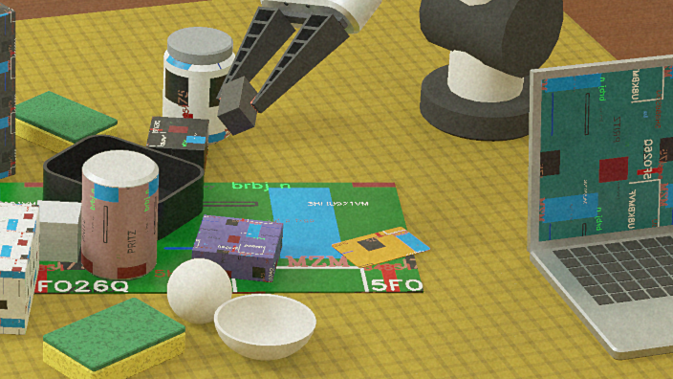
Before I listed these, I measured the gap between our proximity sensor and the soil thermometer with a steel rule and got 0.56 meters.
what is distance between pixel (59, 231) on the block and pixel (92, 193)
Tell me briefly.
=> Just about 0.07 meters.
